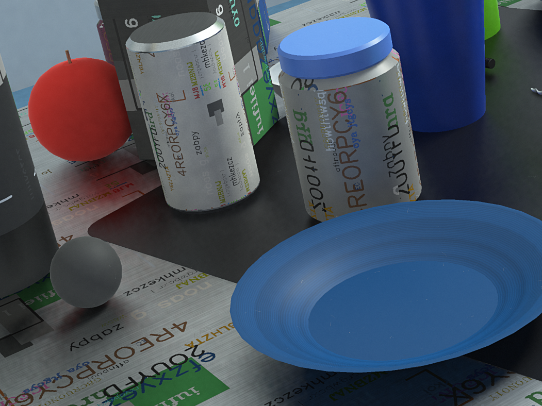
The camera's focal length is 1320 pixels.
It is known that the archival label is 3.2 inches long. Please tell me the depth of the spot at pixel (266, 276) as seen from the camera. Around 29.3 inches.
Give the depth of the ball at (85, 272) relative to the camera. Around 30.3 inches.
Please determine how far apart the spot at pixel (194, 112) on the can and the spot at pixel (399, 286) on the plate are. Around 7.7 inches.
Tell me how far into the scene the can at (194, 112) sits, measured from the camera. Around 33.5 inches.
